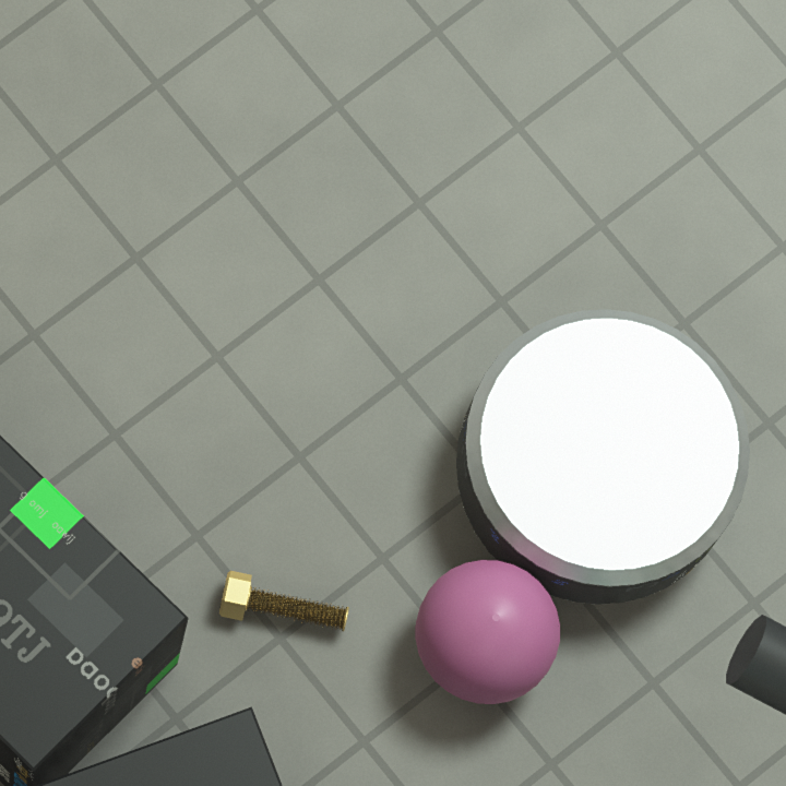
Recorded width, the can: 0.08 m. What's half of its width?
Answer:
0.04 m
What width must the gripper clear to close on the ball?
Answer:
~0.04 m
